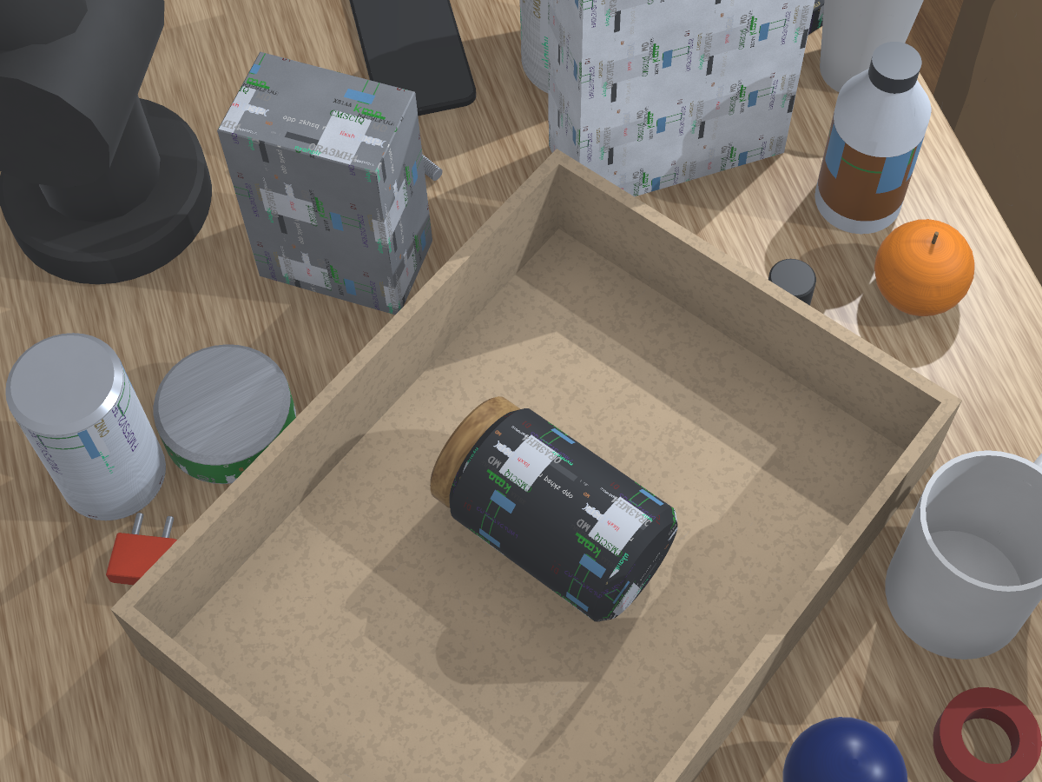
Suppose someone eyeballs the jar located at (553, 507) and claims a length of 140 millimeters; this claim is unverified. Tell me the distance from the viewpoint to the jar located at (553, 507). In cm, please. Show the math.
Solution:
Physical size ≈ 14.3 cm
Edge pixels: (450, 436), (651, 577)
Size in pixels = √((651 - 450)² + (577 - 436)²) = 246 px
Focal length ≈ 1600 px
Distance = focal length × physical size / size in pixels = 1600 × 14.3 / 246 = 93.0 cm
